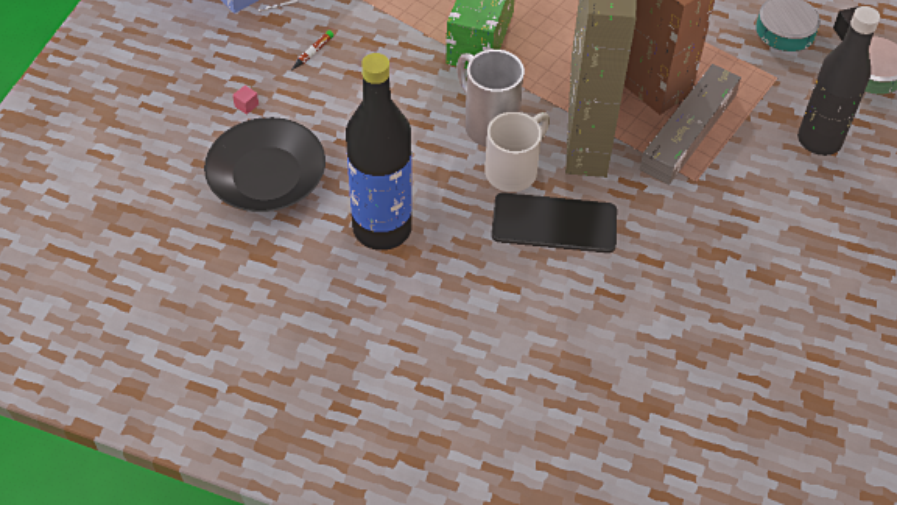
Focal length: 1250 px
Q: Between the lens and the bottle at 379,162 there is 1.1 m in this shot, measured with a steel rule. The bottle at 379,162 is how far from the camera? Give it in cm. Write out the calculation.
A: Depth ~ 110.0 cm, as given
So the depth is 110.0 cm.
